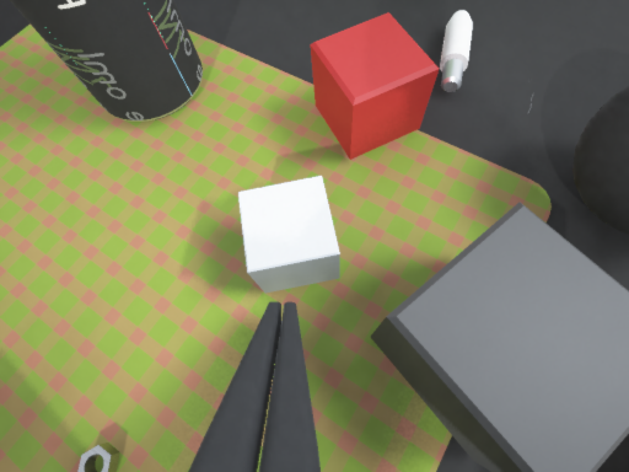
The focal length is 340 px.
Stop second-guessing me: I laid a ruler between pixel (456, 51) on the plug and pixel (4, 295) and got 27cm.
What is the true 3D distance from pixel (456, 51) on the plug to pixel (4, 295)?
27cm
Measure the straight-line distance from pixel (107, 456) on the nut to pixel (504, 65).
28.1cm
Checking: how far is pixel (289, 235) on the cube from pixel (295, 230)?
0.3cm
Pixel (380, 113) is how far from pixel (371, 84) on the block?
1.6cm
